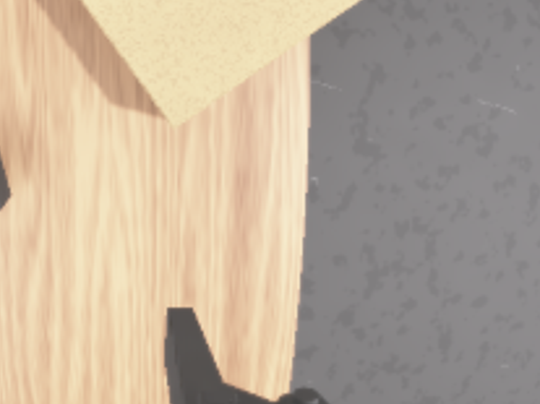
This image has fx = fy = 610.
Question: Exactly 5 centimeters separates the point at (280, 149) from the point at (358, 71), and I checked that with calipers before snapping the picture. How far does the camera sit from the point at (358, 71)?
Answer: That's 27 centimeters.

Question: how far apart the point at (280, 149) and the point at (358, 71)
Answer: Using the given value, 5 centimeters.

